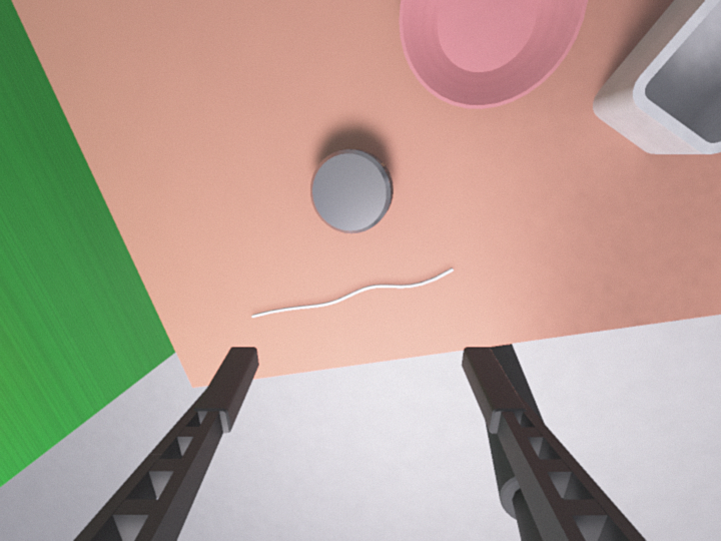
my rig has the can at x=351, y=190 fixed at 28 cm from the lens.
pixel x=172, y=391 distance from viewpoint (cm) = 114
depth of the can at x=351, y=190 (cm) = 28
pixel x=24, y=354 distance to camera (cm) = 39
